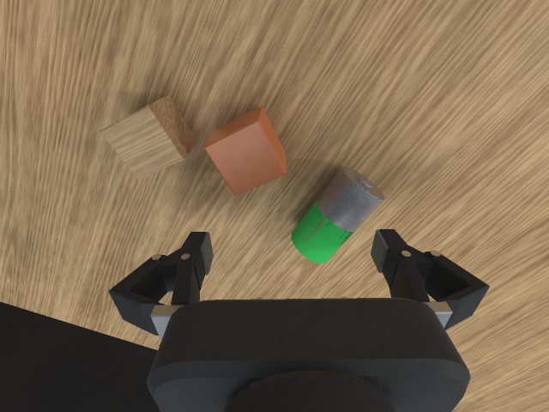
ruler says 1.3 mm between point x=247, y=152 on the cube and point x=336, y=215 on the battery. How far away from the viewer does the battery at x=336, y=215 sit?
165 mm
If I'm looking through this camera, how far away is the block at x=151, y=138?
140 mm
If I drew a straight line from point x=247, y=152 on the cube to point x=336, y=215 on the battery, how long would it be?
That 1.3 mm doesn't fit this picture. I'd estimate 68 mm.
